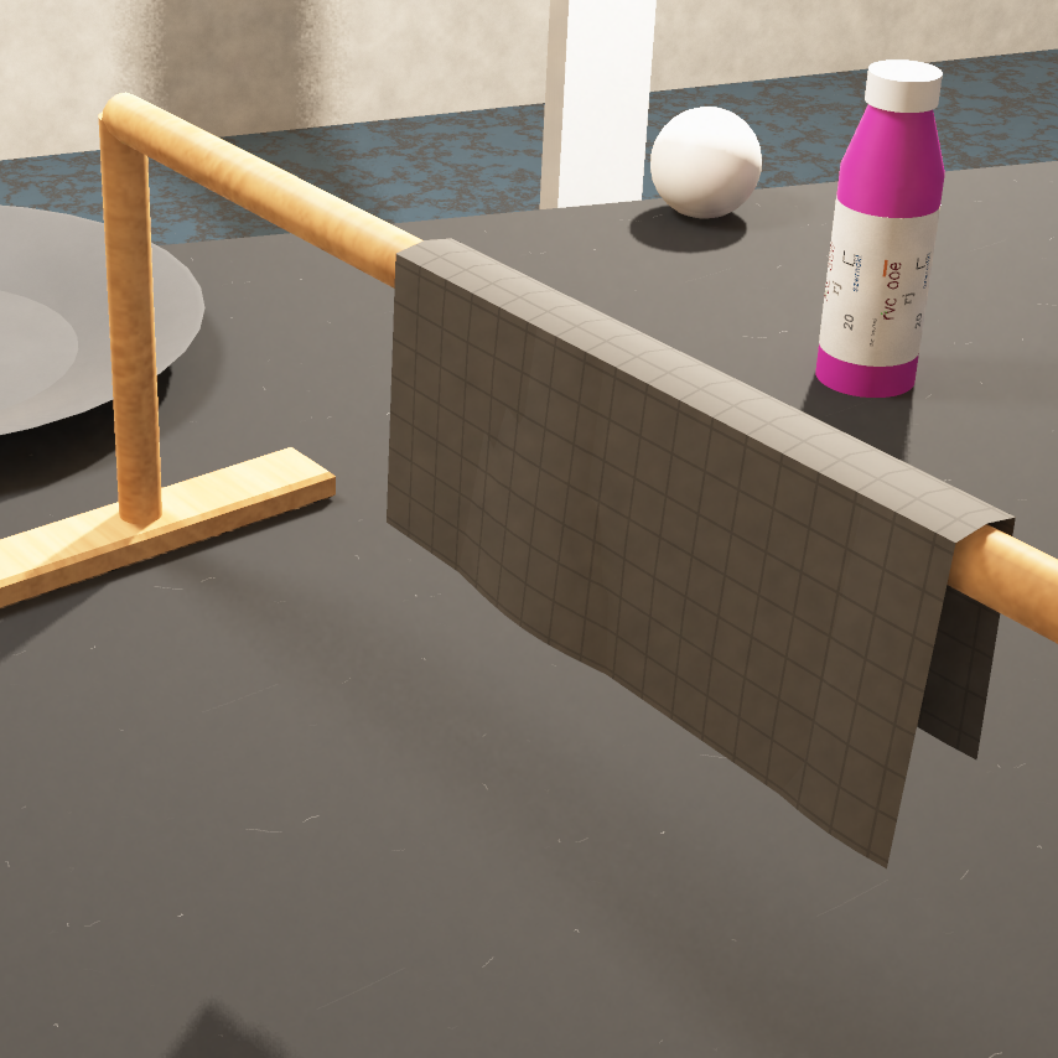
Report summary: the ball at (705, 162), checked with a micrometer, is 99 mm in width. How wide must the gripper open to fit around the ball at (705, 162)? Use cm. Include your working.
Physical span = 9.9 cm (as stated)
So the width is 9.9 cm.
